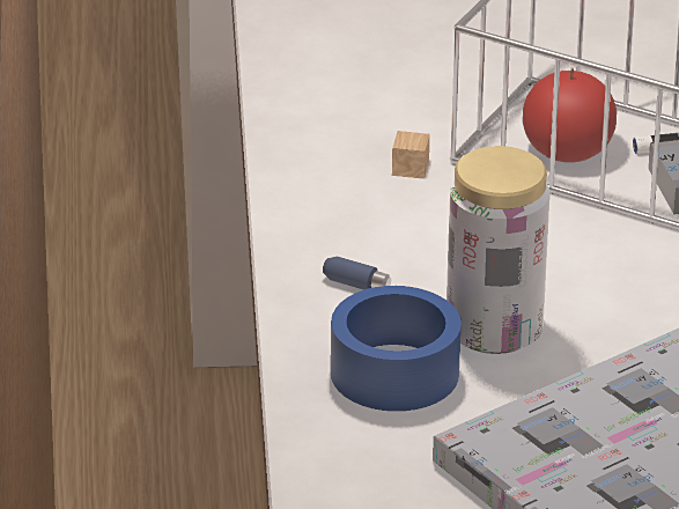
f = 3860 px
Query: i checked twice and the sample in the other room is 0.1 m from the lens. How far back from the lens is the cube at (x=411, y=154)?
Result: 3.19 m
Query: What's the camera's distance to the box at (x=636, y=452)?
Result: 2.85 m
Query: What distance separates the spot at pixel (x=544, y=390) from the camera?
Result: 2.91 m
